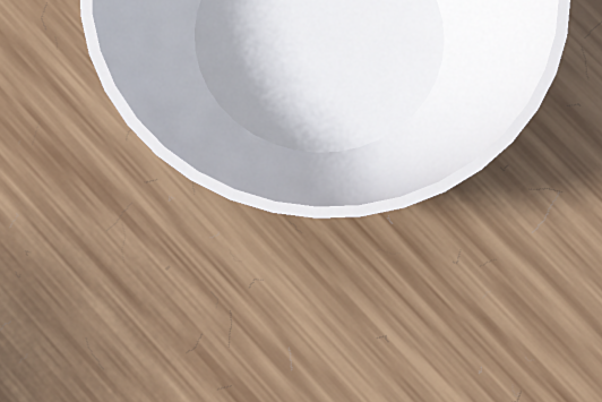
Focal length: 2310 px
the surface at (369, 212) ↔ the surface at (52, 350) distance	0.09 m
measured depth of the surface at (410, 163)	0.61 m
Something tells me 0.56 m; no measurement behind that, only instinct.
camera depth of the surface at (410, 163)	0.61 m
